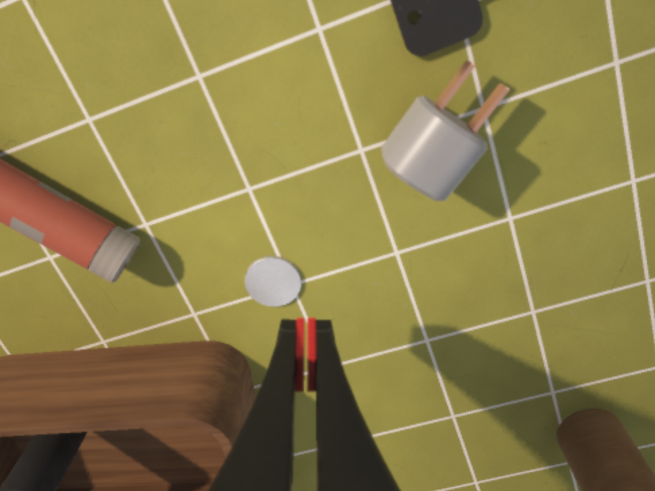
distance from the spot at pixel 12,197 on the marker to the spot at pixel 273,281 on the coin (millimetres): 94
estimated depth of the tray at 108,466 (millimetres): 249
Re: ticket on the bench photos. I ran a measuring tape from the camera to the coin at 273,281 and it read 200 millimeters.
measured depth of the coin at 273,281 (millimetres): 200
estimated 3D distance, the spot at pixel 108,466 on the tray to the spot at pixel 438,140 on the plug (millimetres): 205
